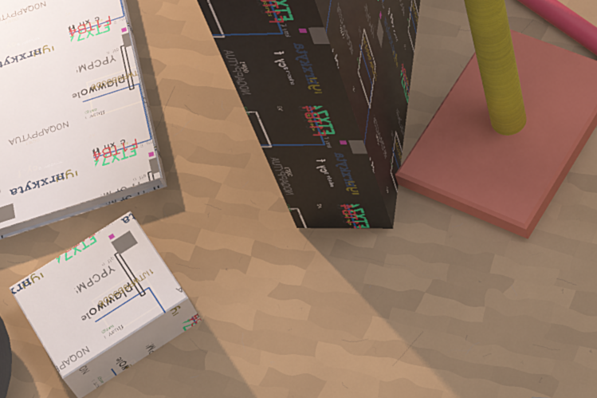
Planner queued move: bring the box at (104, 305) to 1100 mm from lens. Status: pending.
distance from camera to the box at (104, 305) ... 969 mm
